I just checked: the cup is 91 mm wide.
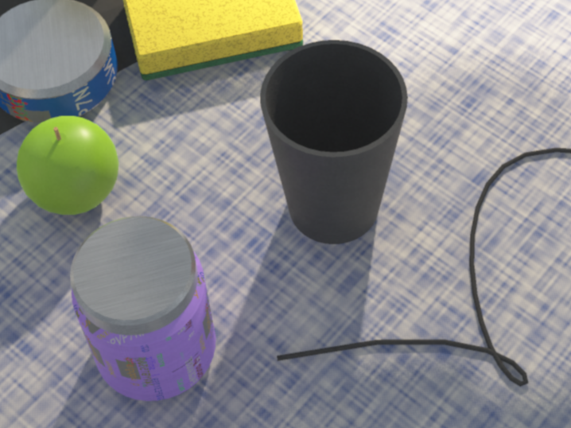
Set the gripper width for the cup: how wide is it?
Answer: 91 mm
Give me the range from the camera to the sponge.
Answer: 946 mm
